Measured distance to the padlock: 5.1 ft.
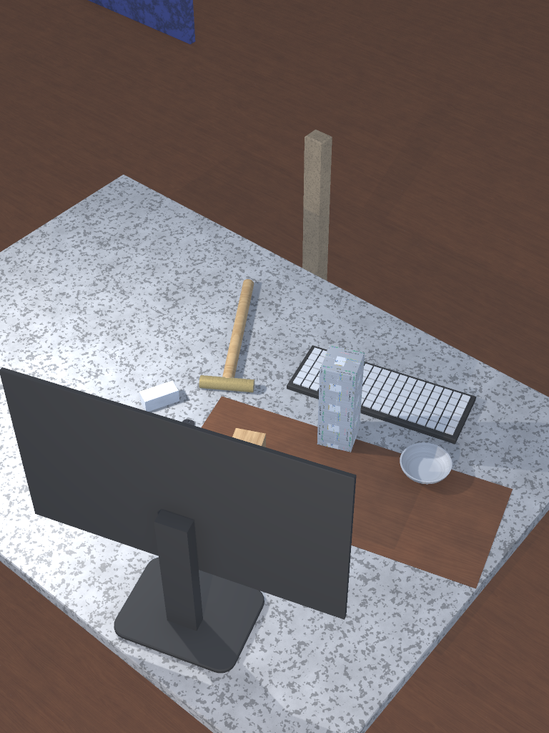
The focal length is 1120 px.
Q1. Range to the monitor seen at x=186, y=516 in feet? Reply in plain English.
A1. Roughly 5.5 ft.

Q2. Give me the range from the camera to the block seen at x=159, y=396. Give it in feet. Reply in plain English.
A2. Looks like 7.3 ft.

